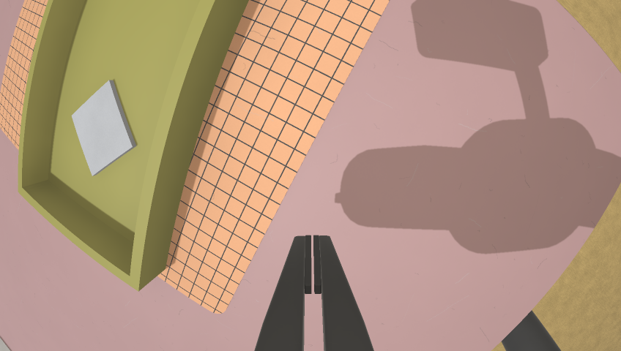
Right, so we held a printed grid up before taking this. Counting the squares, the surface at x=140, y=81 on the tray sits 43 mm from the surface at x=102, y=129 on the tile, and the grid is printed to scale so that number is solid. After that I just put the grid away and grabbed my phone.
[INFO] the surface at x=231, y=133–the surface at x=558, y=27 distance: 199 mm
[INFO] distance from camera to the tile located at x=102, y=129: 167 mm
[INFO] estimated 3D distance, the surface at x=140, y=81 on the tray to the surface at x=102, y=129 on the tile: 43 mm
